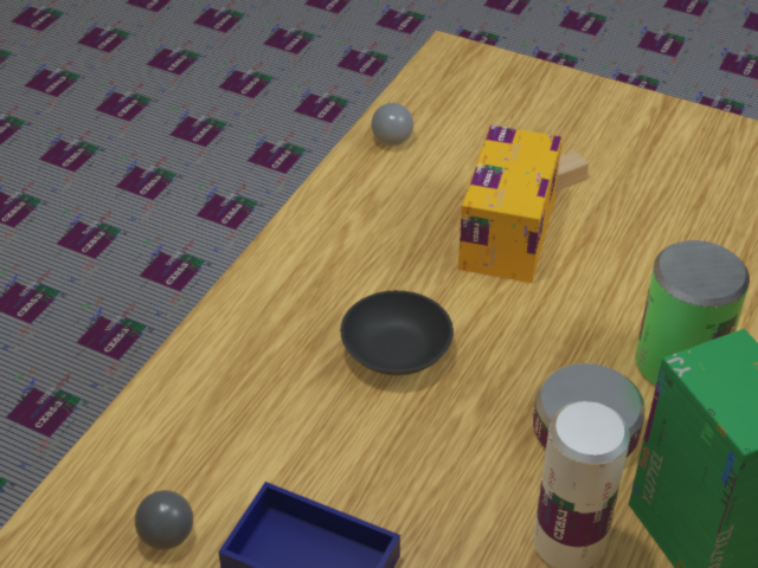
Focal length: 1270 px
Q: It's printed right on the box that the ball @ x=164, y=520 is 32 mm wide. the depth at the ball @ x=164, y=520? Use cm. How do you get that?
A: True size = 3.2 cm (your figure)
Endpoints: (142, 541), (185, 498)
Size in pixels = √((185 - 142)² + (541 - 498)²) = 61 px
Distance from the camera = focal length · true size / size in pixels = 1270 · 3.2 / 61 = 66.6 cm
